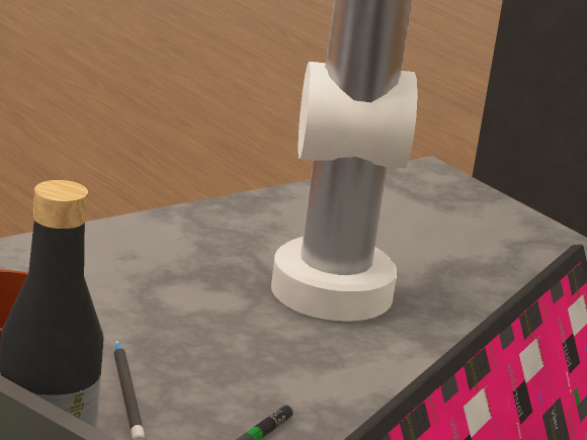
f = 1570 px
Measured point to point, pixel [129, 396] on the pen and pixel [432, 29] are 142.2 inches apart.
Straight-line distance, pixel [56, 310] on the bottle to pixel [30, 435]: 2.8 inches.
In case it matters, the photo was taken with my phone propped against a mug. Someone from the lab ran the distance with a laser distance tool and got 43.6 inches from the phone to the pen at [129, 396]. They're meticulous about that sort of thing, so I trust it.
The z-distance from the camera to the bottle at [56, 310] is 34.7 inches.
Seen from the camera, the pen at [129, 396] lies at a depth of 43.6 inches.
